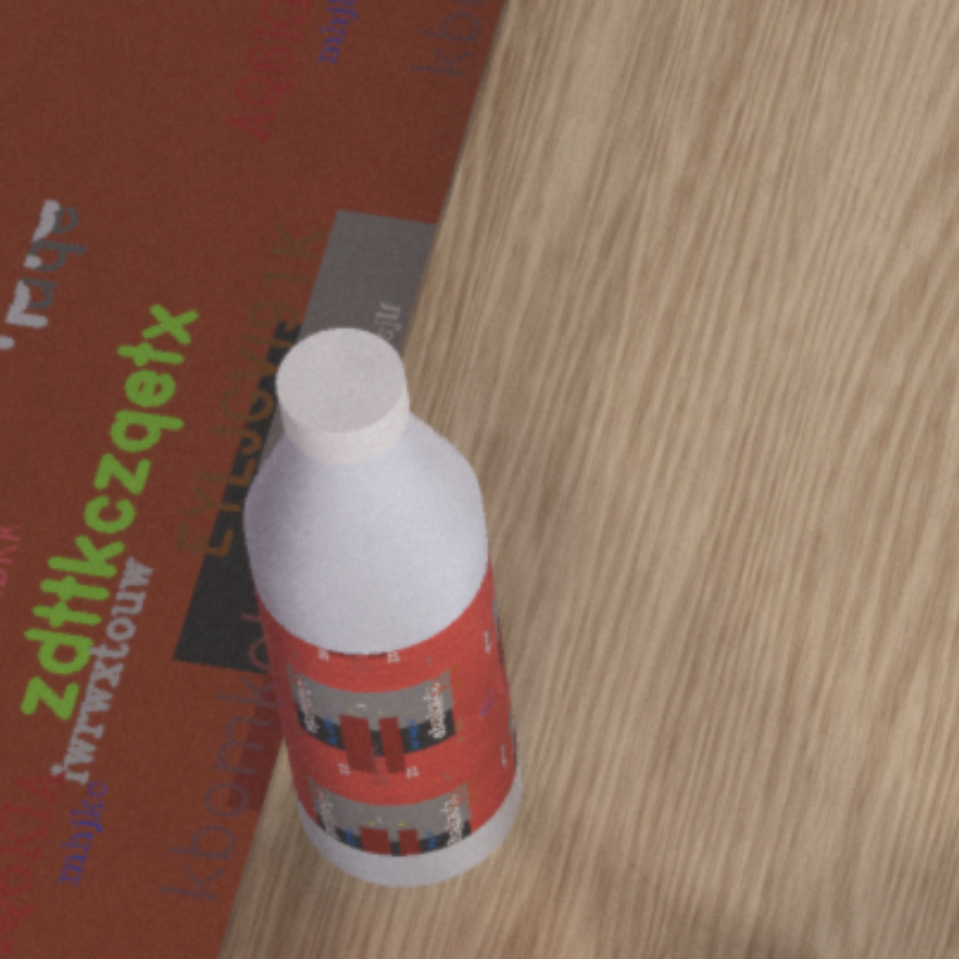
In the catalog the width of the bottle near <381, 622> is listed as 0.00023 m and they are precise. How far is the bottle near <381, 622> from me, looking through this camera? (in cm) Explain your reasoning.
0.00023 m can't be right, so I'll go by the picture.
Real size ≈ 5.7 cm
Endpoints: (261, 625), (494, 588)
Size in the image = sqrt((494 - 261)^2 + (625 - 588)^2) = 236 px
Focal length ≈ 7060 px
Depth = focal length * real size / size in the image = 7060 * 5.7 / 236 = 170.5 cm
